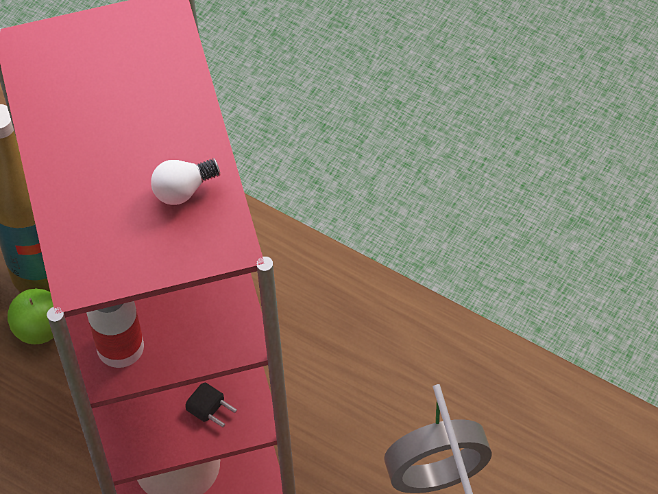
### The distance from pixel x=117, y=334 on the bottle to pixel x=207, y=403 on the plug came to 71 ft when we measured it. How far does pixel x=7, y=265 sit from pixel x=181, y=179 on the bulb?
2 ft

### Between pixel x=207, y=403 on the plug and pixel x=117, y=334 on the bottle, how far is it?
That 71 ft doesn't fit this picture. I'd estimate 0.7 ft.

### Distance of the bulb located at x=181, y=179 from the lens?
5.3 ft

